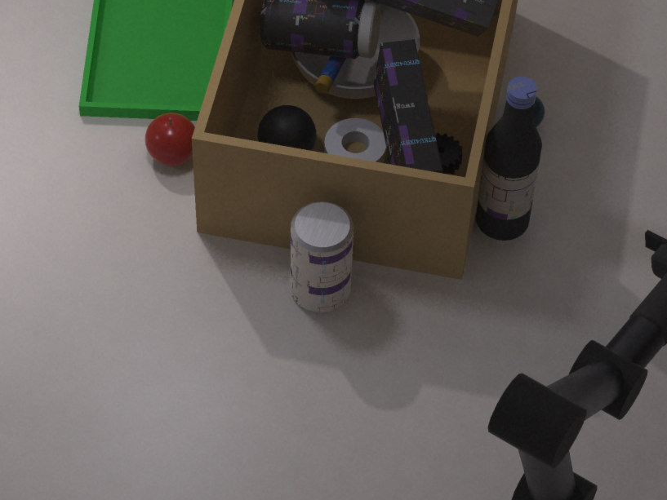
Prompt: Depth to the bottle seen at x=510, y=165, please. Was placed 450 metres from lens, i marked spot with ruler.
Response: It looks closer to 2.18 metres, so I'd double-check that 450 metres.

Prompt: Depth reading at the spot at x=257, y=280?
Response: 2.25 metres

